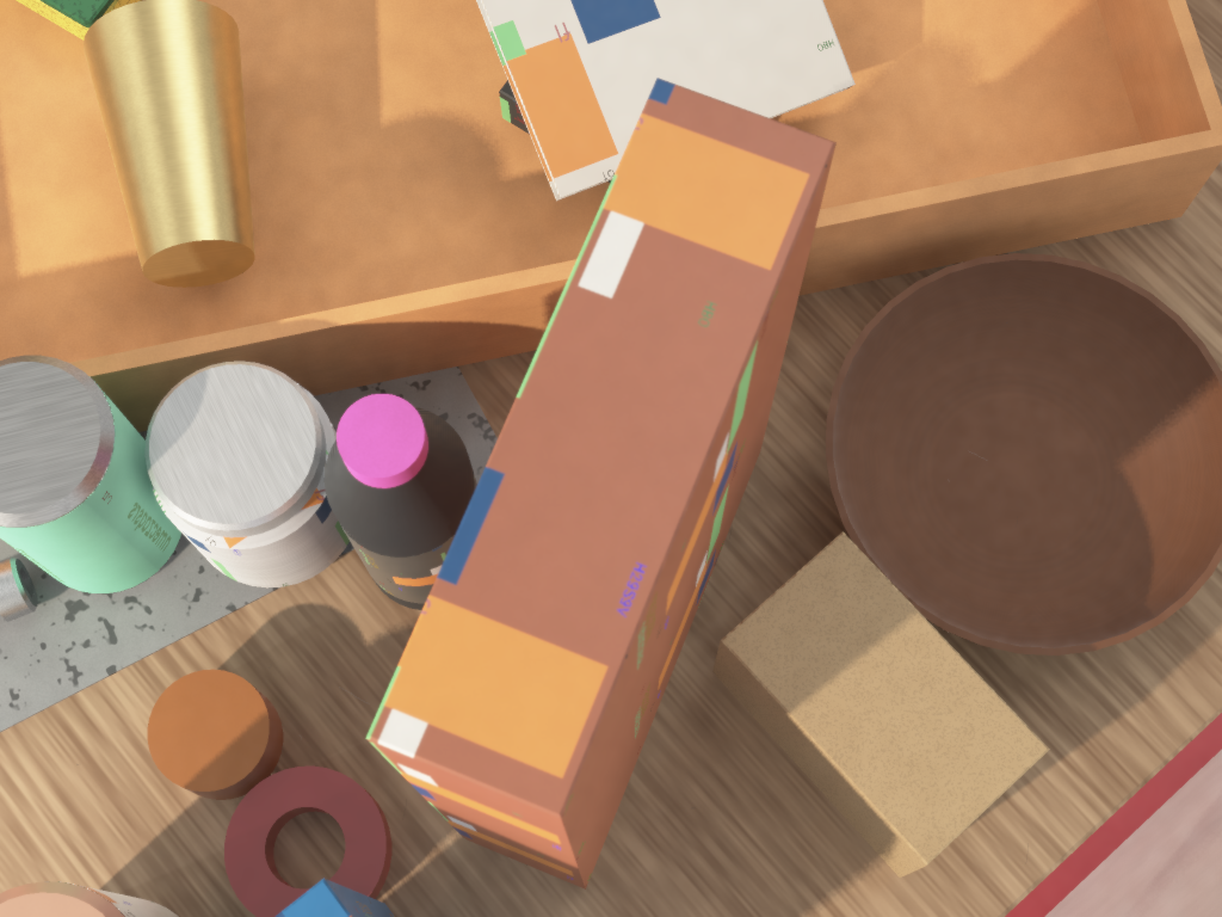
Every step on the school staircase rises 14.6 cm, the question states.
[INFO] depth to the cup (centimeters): 77.5
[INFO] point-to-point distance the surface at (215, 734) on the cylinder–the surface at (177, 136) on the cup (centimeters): 24.7
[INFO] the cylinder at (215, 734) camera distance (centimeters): 73.9
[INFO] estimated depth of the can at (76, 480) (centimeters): 67.3
